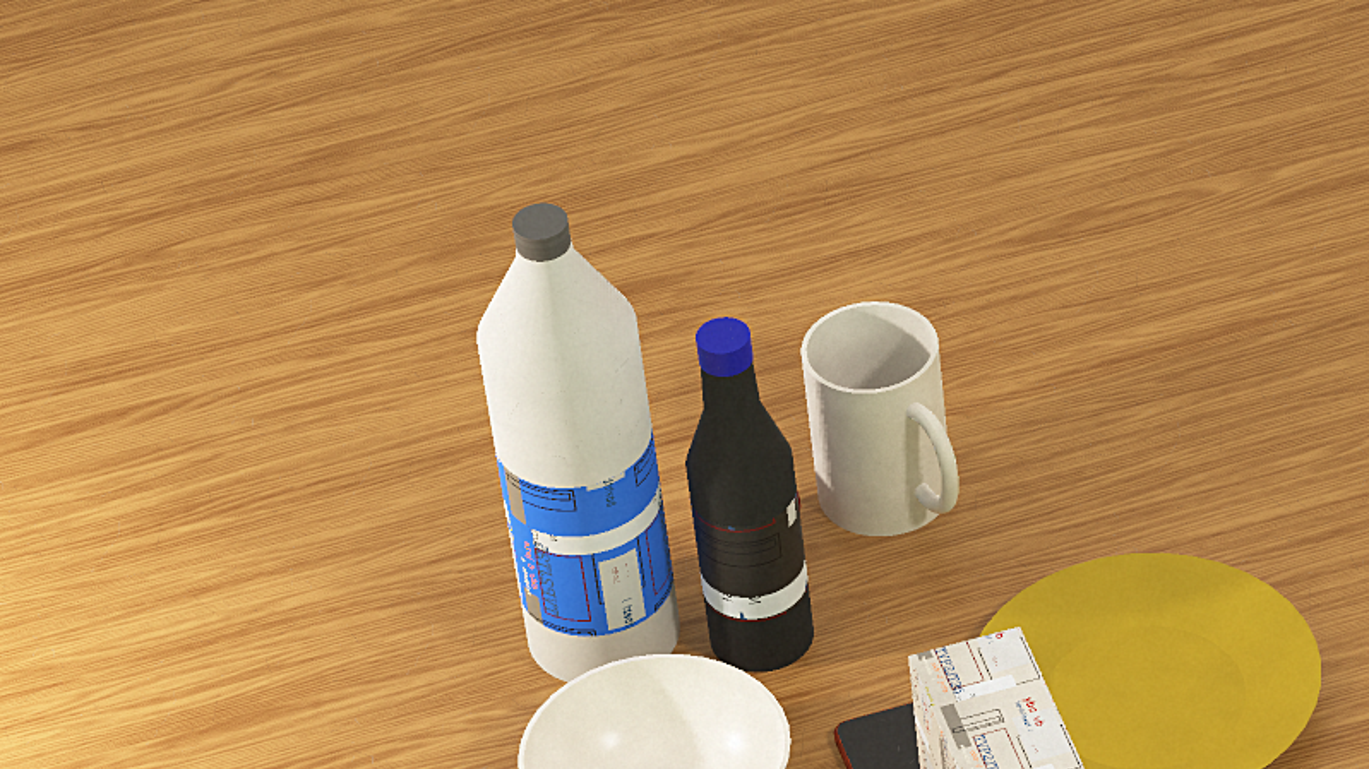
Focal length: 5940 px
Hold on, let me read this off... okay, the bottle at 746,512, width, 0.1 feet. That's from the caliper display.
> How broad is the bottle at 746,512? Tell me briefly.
According to the information above, 0.1 feet.
